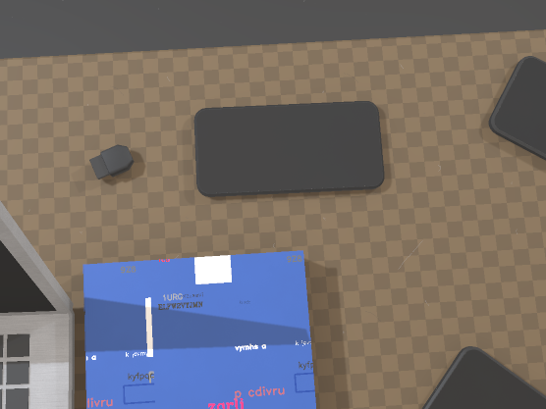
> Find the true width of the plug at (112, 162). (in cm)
Approximately 2.1 cm.
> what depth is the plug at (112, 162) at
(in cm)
Approximately 51.4 cm.
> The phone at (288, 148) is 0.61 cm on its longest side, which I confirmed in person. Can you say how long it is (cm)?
0.61 cm can't be right. It looks like about 14.3 cm.
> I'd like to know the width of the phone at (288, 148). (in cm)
Approximately 6.9 cm.
